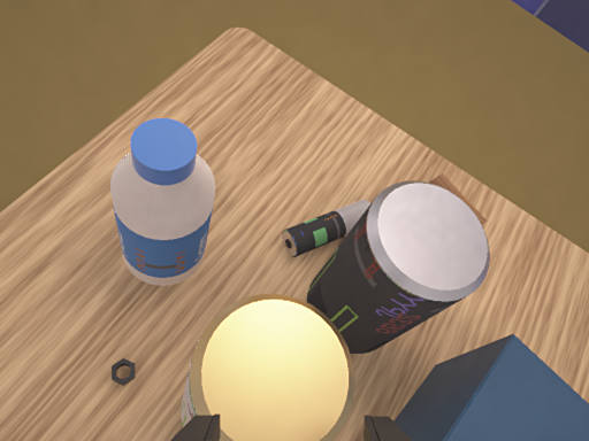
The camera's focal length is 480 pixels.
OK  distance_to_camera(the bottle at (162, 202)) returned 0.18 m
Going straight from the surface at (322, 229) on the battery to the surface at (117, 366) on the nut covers 0.12 m.
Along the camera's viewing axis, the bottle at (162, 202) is 0.18 m out.
